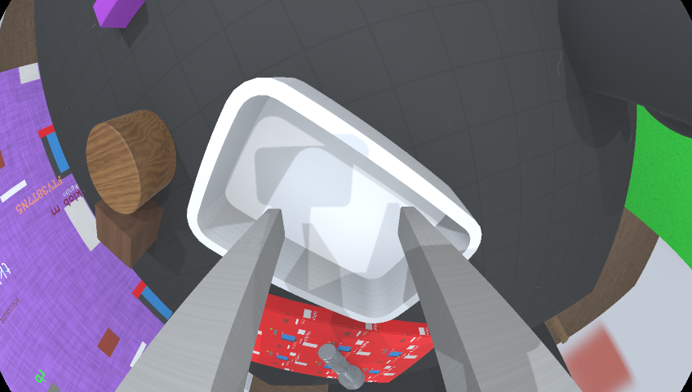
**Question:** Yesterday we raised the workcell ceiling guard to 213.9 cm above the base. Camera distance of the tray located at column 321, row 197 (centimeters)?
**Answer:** 12.9 cm

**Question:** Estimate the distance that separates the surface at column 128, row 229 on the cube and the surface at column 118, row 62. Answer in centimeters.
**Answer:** 11 cm

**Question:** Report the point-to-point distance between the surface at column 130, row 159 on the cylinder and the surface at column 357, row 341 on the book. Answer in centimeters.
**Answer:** 20.6 cm

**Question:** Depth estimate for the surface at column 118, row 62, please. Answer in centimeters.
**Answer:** 8.9 cm

